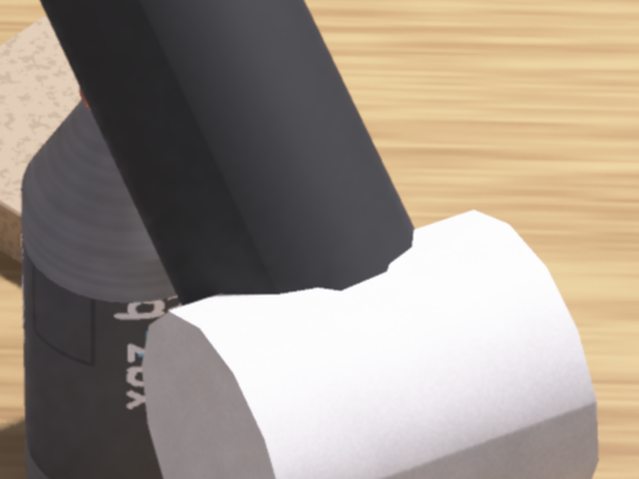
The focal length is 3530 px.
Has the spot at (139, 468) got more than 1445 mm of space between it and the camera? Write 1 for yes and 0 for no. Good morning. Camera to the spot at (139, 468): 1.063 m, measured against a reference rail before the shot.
0.

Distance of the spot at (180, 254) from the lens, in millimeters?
It's 632 mm away.

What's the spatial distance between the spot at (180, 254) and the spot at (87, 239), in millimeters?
377 mm

